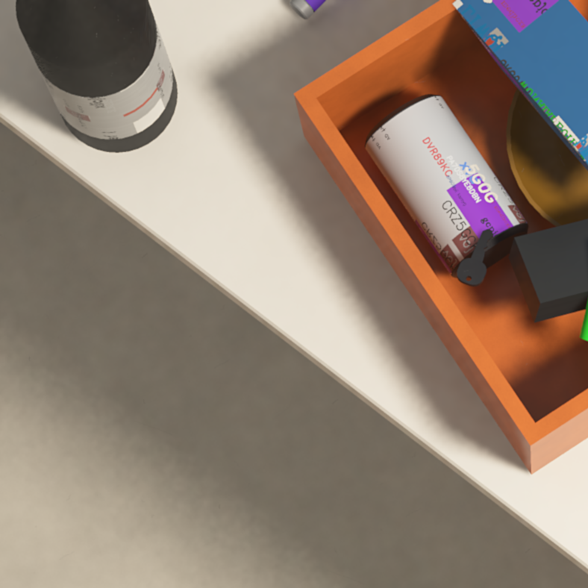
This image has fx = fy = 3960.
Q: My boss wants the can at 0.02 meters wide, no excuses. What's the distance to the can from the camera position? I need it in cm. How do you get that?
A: True size: about 6.5 cm
Endpoints: (408, 211), (484, 160)
Size in pixels = sqrt((484 - 408)^2 + (211 - 160)^2) = 92 px
Depth = focal length * true size / size in pixels = 3960 * 6.5 / 92 = 279.8 cm
